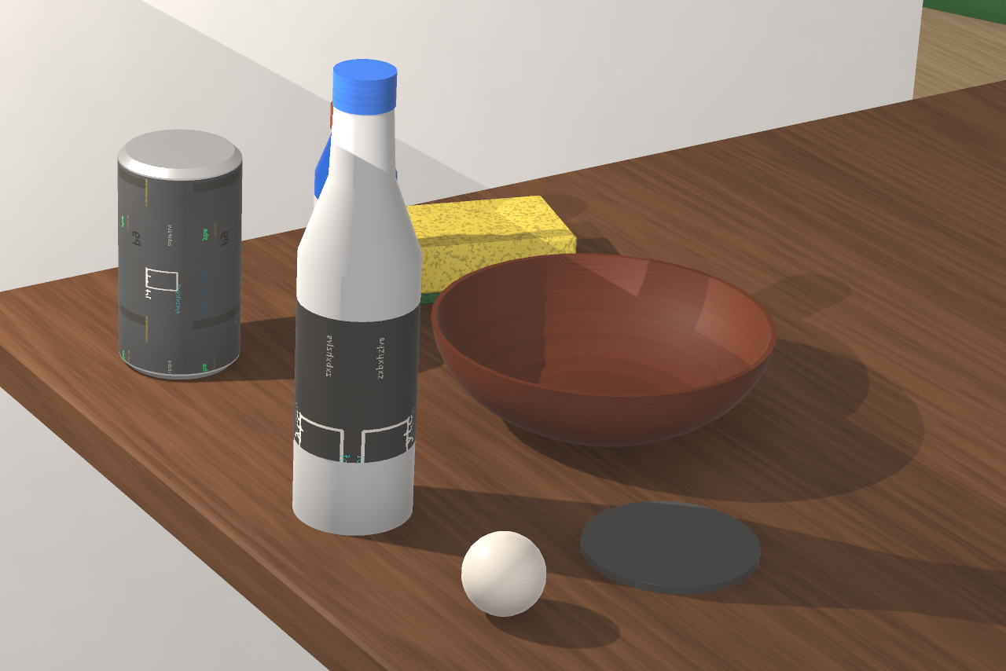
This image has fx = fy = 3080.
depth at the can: 1.62 m.
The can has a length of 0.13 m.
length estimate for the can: 0.13 m.
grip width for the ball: 0.04 m.
